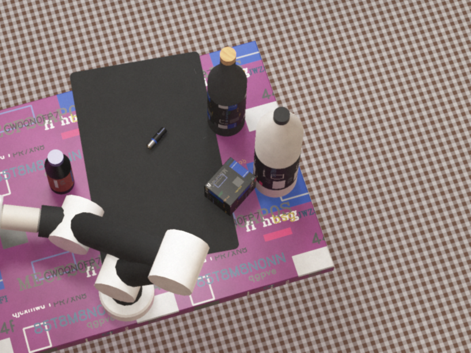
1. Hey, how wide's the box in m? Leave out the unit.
0.09
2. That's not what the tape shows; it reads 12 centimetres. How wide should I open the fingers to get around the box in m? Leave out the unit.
0.12
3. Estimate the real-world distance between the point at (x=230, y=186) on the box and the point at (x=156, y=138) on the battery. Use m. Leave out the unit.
0.25
